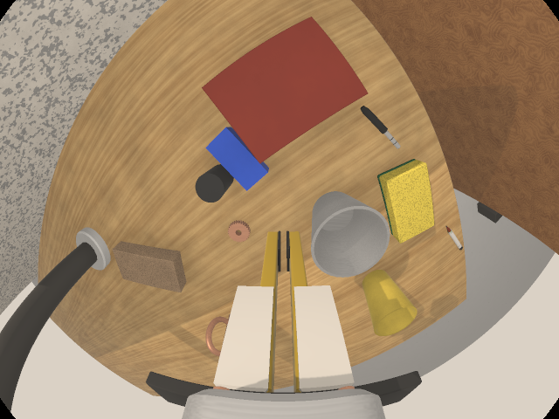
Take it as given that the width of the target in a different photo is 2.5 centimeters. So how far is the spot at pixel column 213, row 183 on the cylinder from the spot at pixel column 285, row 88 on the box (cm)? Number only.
11.9
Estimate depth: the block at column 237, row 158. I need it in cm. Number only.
22
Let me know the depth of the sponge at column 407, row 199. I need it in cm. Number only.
23.2
